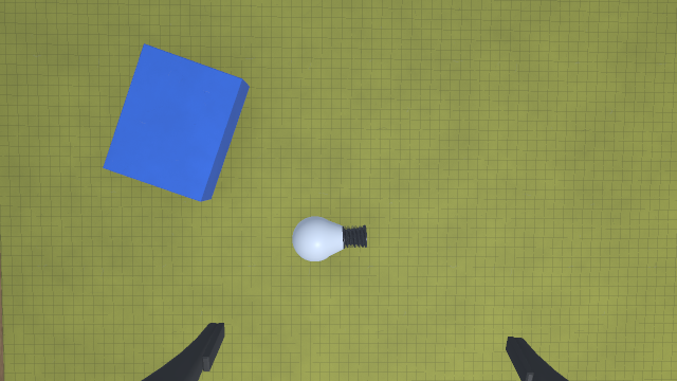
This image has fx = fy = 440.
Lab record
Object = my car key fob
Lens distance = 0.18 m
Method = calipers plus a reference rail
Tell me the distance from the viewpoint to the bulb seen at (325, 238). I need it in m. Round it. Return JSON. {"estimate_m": 0.46}
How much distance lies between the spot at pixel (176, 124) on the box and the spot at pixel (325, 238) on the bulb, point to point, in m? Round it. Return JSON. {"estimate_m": 0.19}
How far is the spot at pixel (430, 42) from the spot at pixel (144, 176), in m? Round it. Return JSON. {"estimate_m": 0.34}
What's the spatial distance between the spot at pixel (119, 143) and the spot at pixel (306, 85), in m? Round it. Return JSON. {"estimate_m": 0.21}
